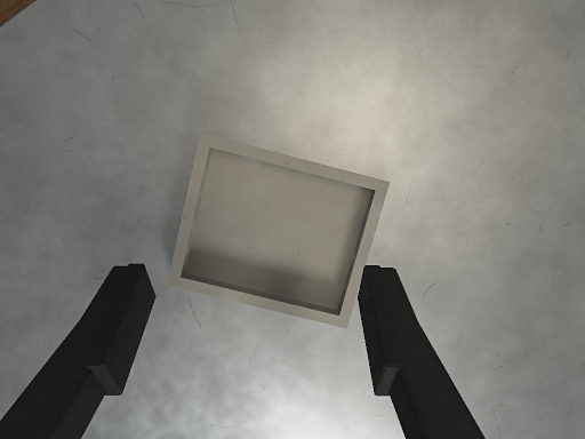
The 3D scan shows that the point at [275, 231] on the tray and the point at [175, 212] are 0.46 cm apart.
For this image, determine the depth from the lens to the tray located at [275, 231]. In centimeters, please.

Roughly 24.6 cm

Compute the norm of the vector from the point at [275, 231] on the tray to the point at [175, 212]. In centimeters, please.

I think there's been a mix-up: it looks like 6.9 cm, not 0.46 cm.

